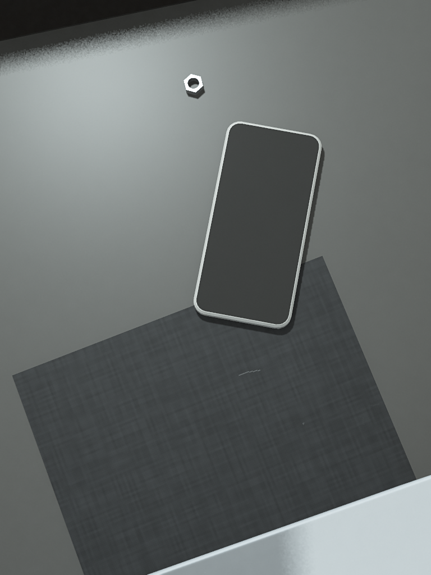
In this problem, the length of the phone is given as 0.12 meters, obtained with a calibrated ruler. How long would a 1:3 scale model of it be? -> It works out to 0.04 meters.
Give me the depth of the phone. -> The depth is 0.73 meters.
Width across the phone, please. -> 0.06 meters wide.
